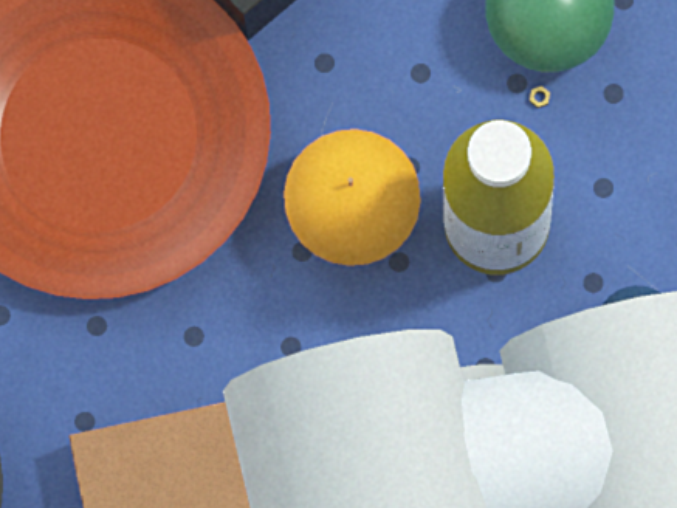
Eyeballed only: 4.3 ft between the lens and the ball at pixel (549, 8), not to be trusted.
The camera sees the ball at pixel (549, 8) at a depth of 7.8 ft.
